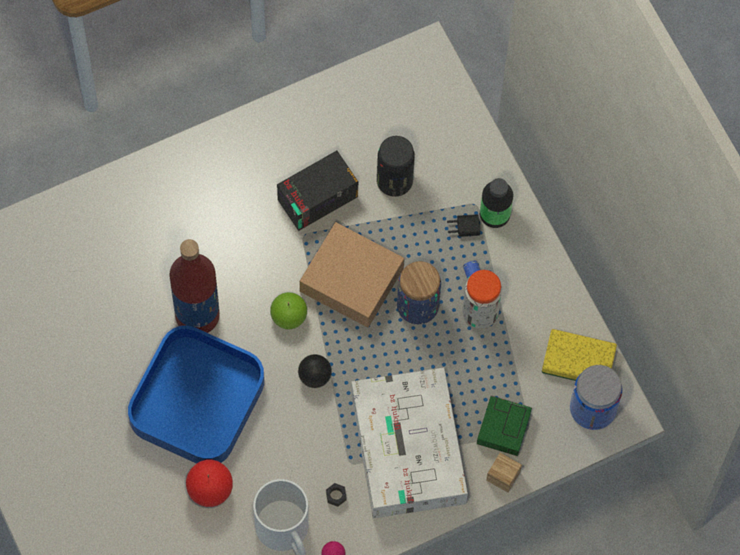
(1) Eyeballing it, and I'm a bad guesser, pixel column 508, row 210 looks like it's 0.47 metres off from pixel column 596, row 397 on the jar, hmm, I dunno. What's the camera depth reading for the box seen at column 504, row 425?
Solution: 4.62 metres.
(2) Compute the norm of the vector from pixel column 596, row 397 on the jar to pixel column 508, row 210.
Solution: 0.38 metres.
